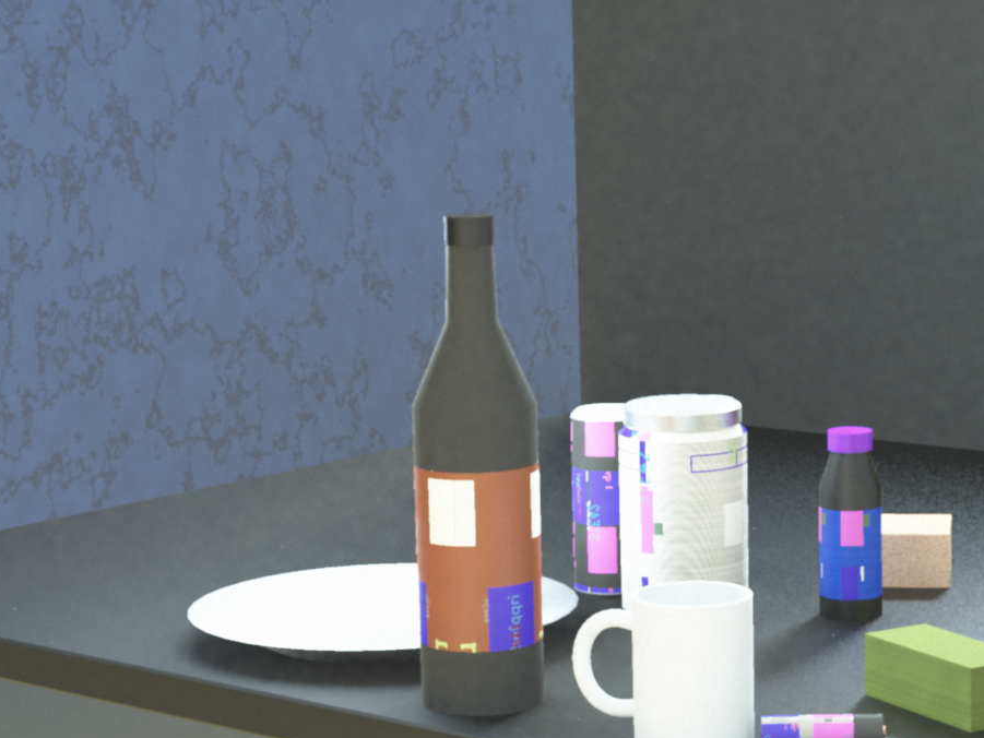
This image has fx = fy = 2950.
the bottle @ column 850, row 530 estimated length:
0.13 m.
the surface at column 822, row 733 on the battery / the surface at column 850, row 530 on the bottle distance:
0.34 m.
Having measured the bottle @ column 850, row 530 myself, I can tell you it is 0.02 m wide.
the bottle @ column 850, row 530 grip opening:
0.02 m.
